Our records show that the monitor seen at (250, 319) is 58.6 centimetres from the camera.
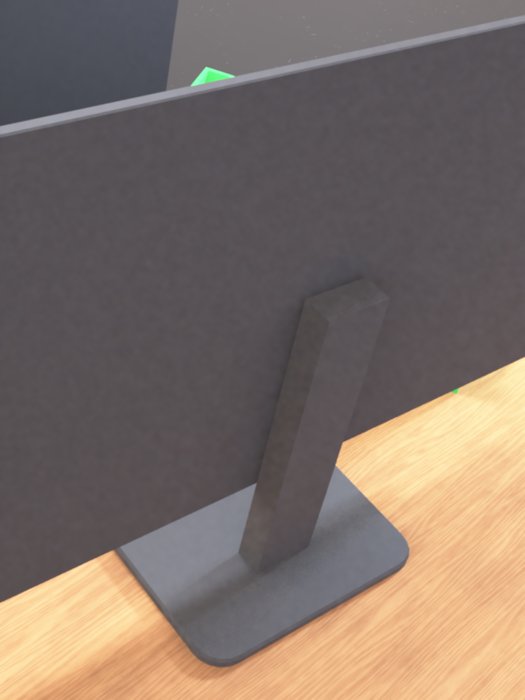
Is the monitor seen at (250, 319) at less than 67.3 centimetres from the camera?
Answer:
yes
